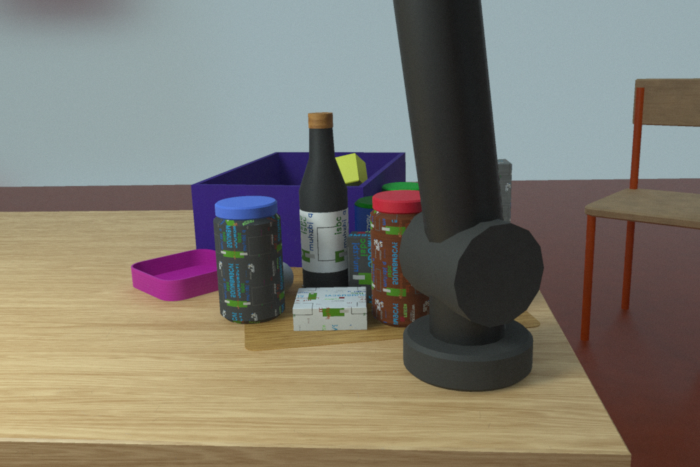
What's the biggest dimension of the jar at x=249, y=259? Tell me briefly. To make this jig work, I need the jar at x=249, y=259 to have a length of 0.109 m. Estimated 0.145 m.
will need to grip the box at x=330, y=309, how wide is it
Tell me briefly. Just about 0.082 m.
